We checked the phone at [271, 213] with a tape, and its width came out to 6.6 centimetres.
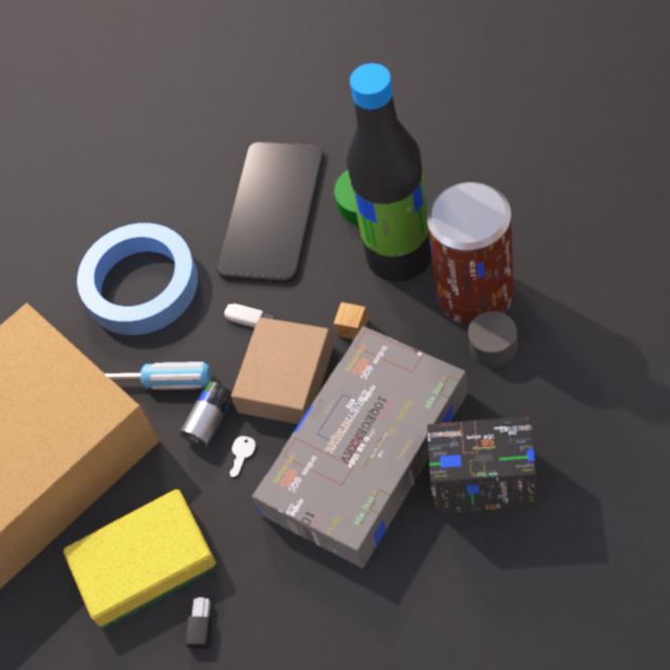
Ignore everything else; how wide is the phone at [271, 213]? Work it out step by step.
Physical size ≈ 6.6 cm, as given
Answer: 6.6 cm
